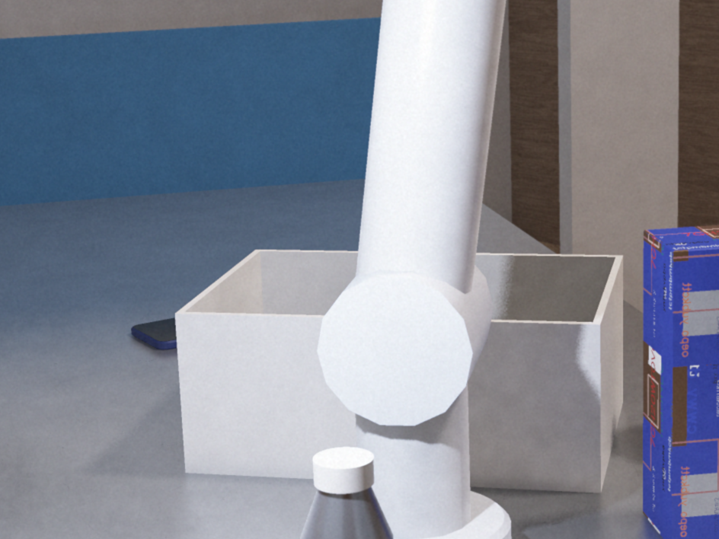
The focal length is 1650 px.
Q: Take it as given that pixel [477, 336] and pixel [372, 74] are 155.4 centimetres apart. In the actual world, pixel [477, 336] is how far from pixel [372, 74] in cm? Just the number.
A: 155.4
